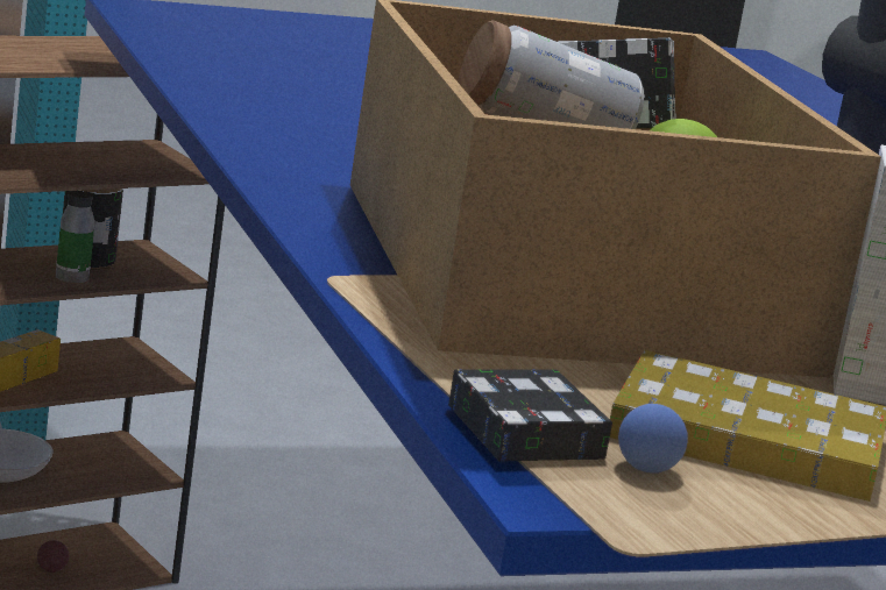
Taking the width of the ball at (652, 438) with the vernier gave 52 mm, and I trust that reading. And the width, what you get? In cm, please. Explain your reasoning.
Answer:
True size ≈ 5.2 cm (as stated)
There's nothing to calculate: the width is 5.2 cm.
